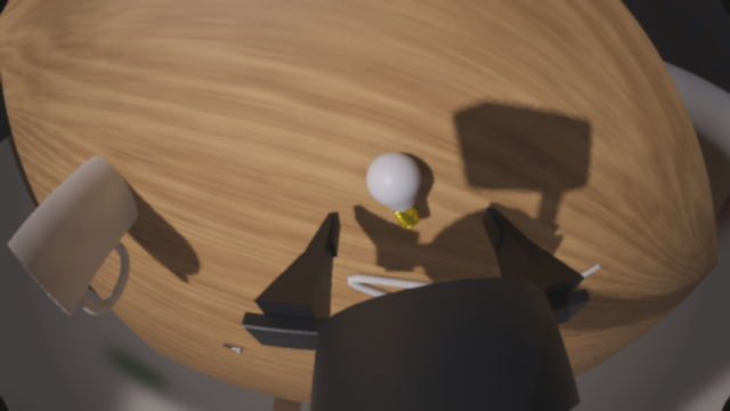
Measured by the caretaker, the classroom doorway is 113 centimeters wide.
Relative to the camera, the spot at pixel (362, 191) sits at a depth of 13.6 centimeters.
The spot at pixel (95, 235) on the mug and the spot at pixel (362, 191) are 19.4 centimeters apart.
